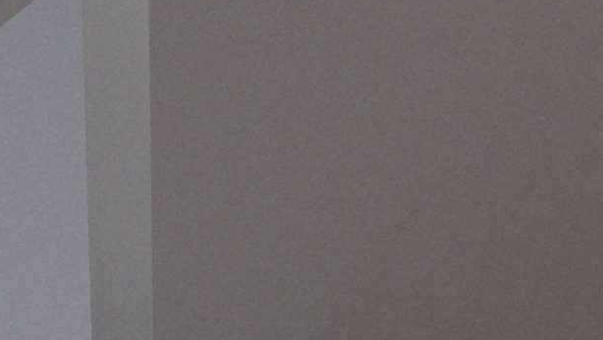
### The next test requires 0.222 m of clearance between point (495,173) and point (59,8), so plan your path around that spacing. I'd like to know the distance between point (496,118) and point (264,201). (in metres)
approx. 0.087 m

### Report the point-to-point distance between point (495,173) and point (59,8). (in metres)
approx. 0.183 m

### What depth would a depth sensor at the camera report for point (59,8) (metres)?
approx. 0.865 m

